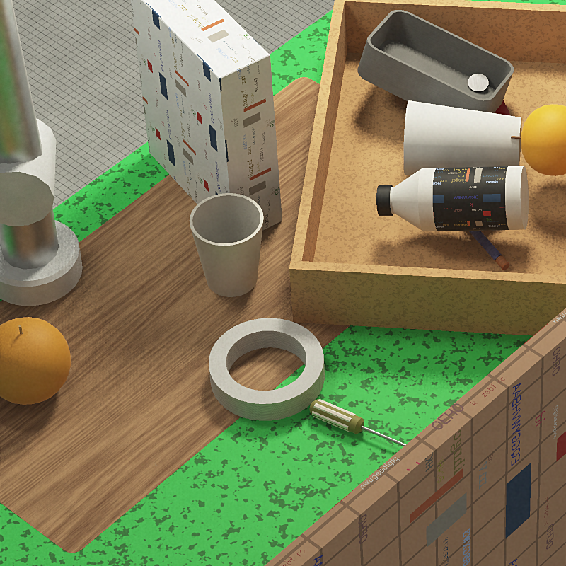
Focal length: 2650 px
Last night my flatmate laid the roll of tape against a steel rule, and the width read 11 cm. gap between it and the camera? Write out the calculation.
Physical size ≈ 11.0 cm (given)
Opposite edges: (209, 369), (324, 369)
Apparent size = 324 - 209 = 115 px
Depth = focal length * physical size / apparent size = 2650 * 11.0 / 115 = 253.5 cm
